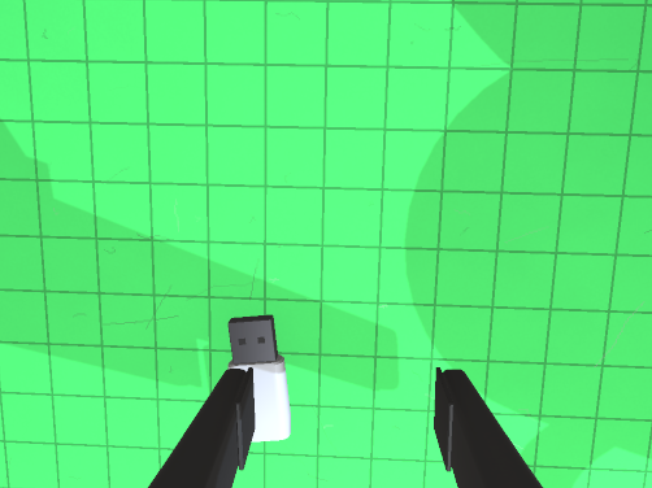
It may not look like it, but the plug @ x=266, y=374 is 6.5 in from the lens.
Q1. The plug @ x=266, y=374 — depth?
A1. 6.5 in

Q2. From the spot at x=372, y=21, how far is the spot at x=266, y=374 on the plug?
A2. 4 in

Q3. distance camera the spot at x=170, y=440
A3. 7 in

